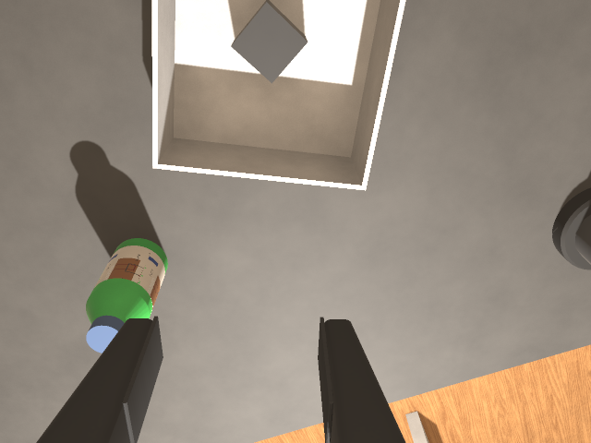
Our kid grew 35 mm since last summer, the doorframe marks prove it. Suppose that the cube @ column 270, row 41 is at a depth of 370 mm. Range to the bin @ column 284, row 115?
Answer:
438 mm from the camera.
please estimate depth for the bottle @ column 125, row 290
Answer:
That's 419 mm.
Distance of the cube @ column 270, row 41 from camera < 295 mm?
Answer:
no
